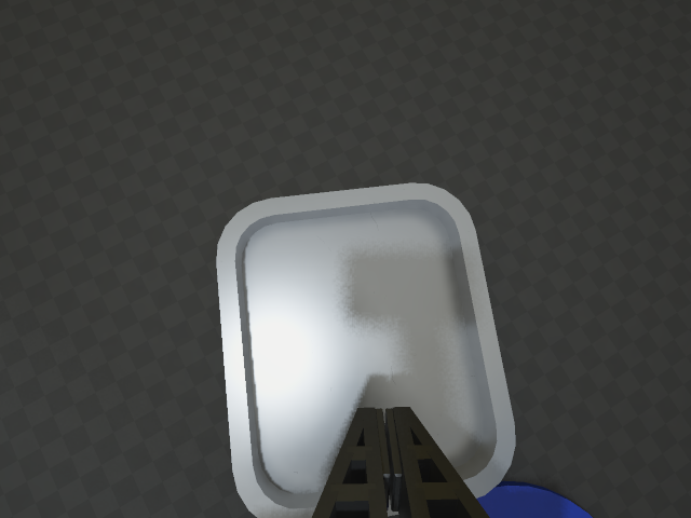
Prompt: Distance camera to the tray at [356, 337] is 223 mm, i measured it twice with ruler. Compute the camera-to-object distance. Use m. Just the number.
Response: 0.223

